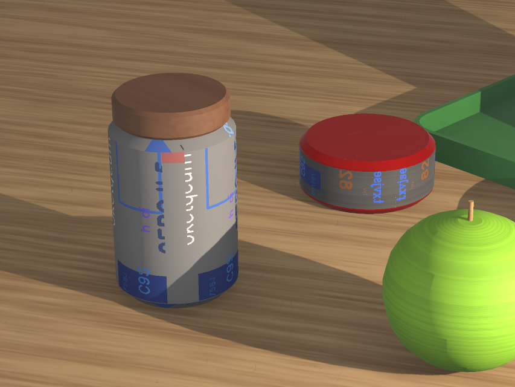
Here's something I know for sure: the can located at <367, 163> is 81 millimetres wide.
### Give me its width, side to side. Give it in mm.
81 millimetres

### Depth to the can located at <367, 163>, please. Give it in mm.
approx. 893 millimetres

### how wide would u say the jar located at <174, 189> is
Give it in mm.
approx. 65 millimetres

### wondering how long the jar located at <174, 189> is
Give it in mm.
approx. 123 millimetres

